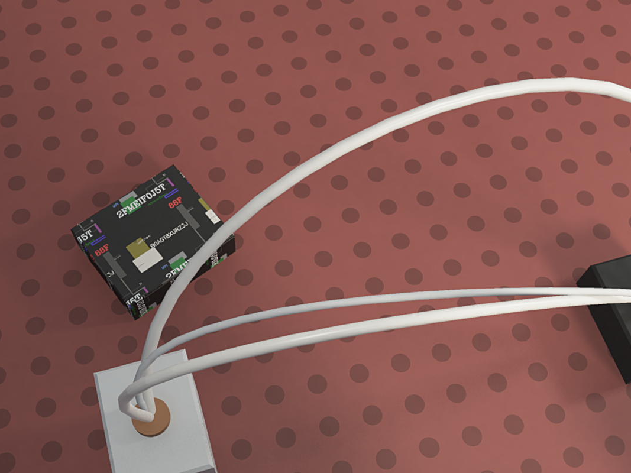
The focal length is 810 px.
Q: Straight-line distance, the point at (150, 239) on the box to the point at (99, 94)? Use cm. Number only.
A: 16
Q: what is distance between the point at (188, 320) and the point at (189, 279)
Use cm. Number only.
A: 17
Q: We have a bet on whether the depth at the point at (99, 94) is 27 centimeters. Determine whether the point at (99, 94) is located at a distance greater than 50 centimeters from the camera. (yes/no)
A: Yes
